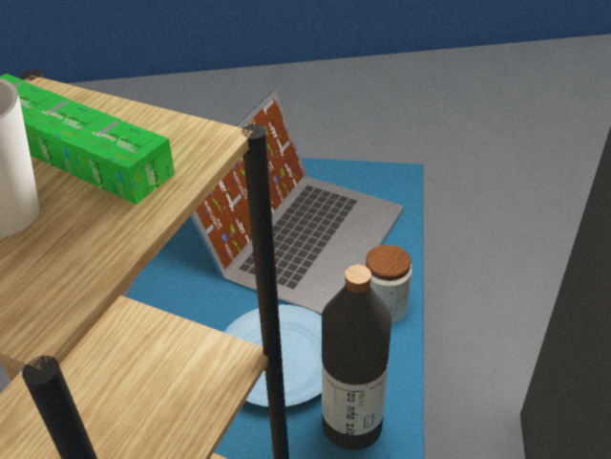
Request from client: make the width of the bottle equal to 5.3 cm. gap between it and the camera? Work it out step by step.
Physical size ≈ 8.3 cm
Opposite edges: (322, 357), (388, 357)
Size in the image = 388 - 322 = 66 px
Focal length ≈ 710 px
Distance from the camera = focal length × physical size / size in the image = 710 × 8.3 / 66 = 89.3 cm
